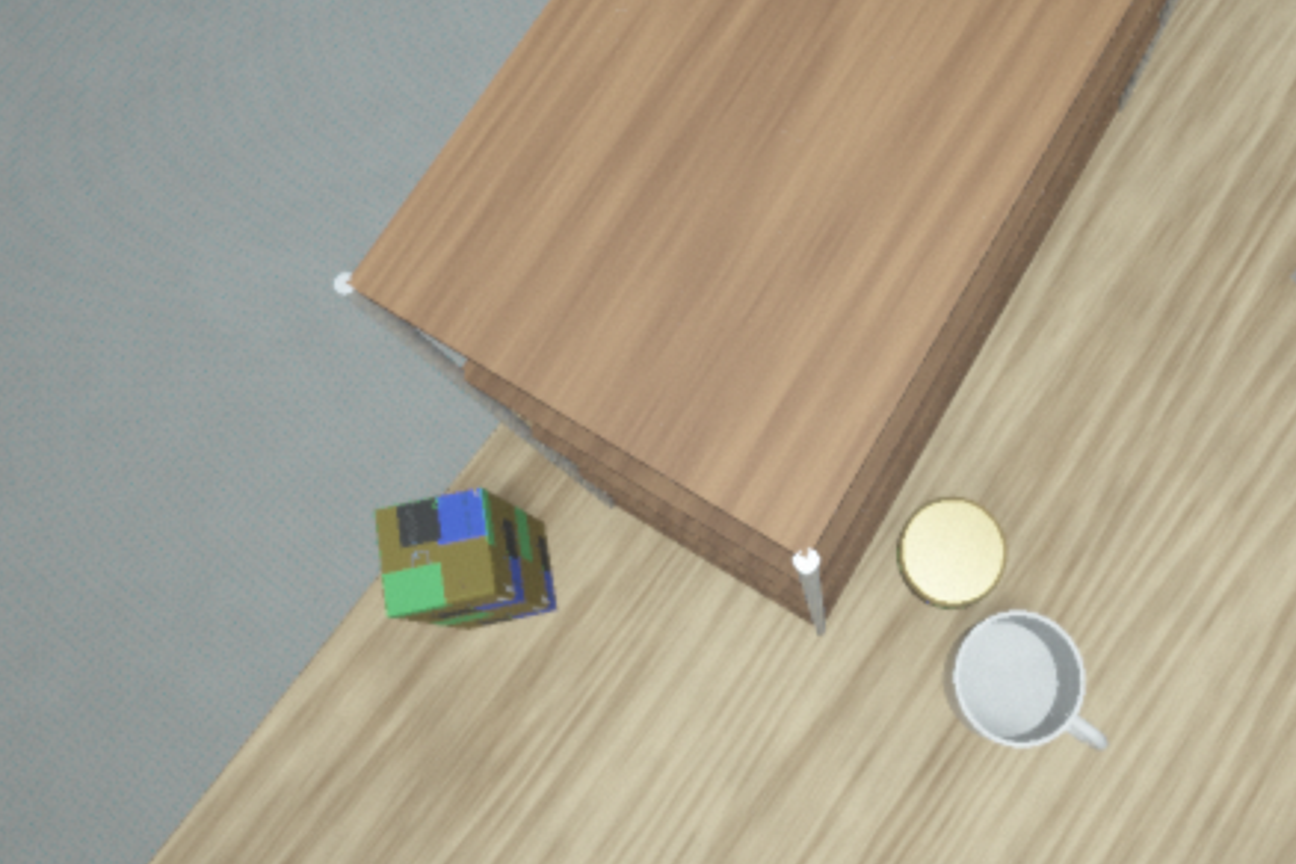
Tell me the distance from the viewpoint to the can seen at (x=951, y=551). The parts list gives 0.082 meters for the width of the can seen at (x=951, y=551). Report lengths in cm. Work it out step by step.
True size = 8.2 cm (as stated)
Endpoints: (898, 553), (1004, 553)
Size in pixels = 1004 − 898 = 106 px
Focal length ≈ 1390 px
Distance from the camera = focal length × true size ÷ size in pixels = 1390 × 8.2 ÷ 106 = 107.5 cm
